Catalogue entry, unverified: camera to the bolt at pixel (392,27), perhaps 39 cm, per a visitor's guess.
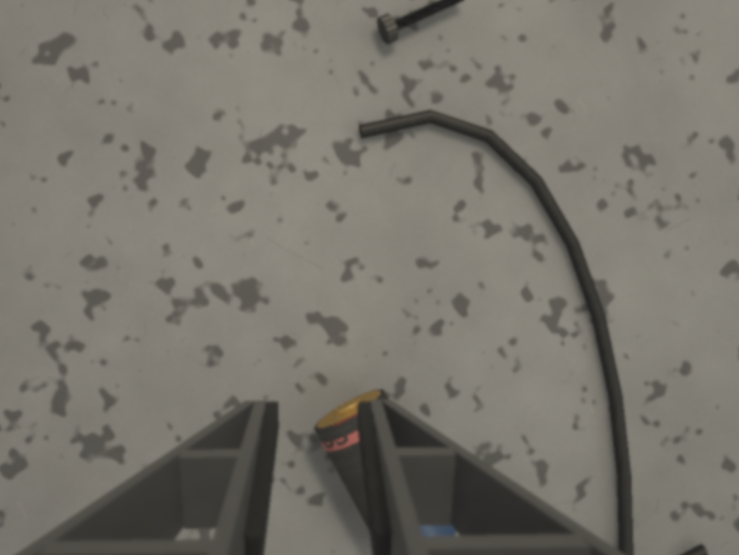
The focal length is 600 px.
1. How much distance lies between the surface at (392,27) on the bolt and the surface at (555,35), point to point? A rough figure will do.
Close to 6 cm.
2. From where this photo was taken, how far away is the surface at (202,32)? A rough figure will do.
Its depth is about 21 cm.
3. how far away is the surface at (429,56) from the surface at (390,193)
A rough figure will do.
My estimate is 5 cm.
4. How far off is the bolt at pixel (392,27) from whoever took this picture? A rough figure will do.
Roughly 21 cm from the viewpoint.
